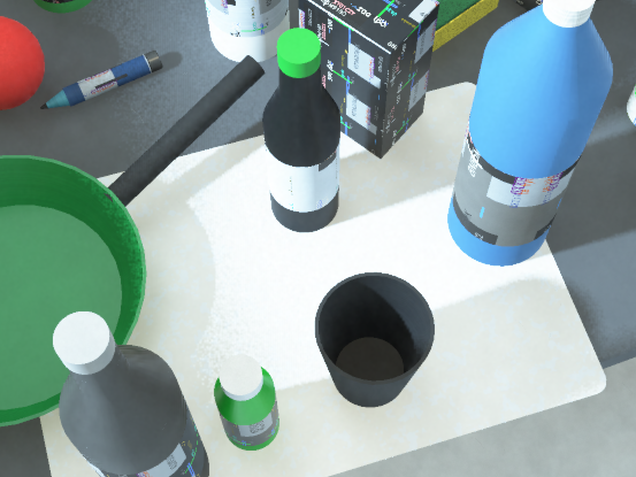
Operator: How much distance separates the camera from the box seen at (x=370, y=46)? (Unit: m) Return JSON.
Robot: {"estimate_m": 0.821}
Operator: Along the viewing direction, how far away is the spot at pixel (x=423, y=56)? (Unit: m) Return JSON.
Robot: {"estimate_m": 0.88}
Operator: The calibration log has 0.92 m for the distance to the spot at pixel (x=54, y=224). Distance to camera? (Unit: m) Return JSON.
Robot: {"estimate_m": 0.92}
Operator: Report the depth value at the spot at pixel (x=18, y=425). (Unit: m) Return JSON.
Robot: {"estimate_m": 0.847}
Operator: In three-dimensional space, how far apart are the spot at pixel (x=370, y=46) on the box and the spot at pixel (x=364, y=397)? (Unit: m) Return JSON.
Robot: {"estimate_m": 0.269}
